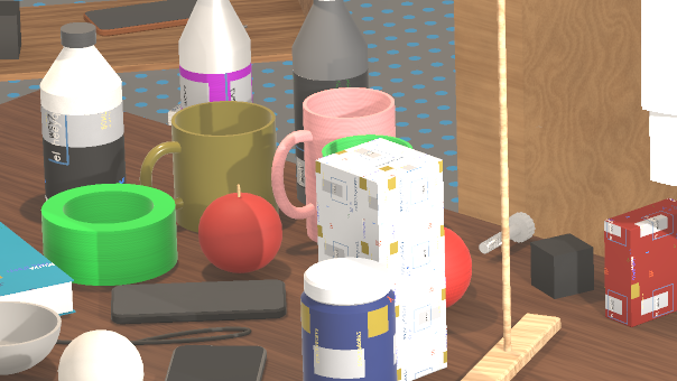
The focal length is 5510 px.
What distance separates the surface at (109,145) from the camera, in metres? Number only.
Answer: 4.67
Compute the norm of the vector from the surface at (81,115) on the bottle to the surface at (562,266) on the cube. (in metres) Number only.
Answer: 0.45
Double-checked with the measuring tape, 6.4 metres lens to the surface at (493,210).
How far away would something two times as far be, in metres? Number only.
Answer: 12.8
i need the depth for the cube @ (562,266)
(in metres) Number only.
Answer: 4.59
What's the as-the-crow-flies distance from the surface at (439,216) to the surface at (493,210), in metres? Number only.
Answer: 1.99
